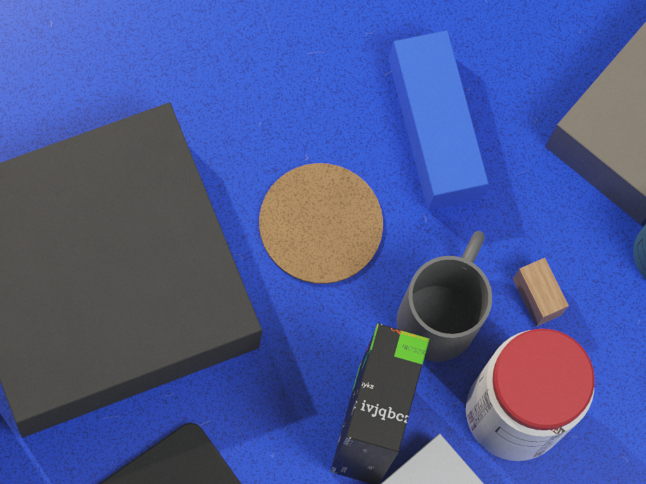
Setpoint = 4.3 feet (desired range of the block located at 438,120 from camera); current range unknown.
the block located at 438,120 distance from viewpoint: 5.7 feet
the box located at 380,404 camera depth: 5.1 feet
